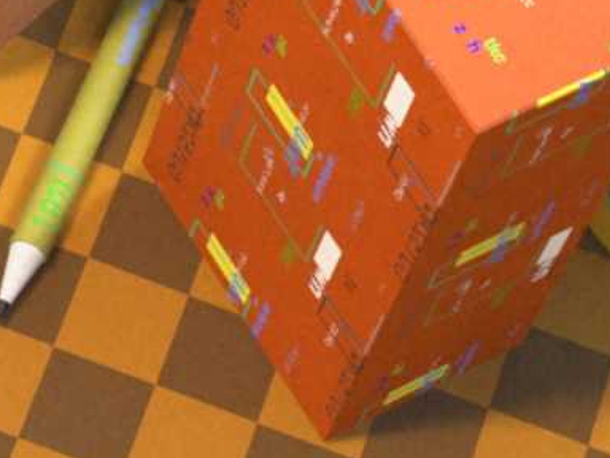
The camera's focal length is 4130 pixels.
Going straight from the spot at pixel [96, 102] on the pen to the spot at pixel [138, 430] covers 0.089 metres.
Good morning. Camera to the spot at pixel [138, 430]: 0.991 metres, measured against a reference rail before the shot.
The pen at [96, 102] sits 1.02 metres from the camera.
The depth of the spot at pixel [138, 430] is 0.991 metres.
